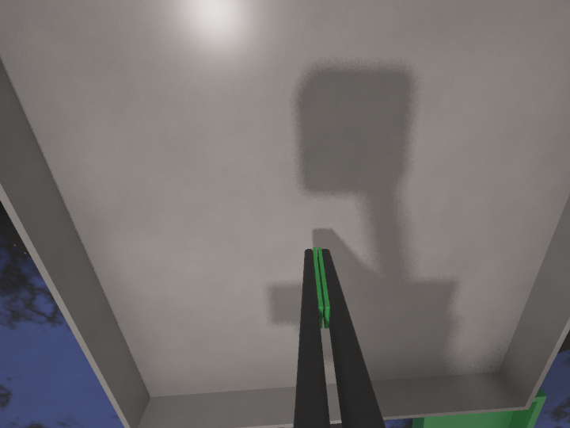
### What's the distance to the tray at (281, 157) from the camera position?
13.1 cm

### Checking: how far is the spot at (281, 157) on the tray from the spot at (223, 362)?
14.3 cm

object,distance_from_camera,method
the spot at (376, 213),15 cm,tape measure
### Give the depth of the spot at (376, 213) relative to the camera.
15 cm

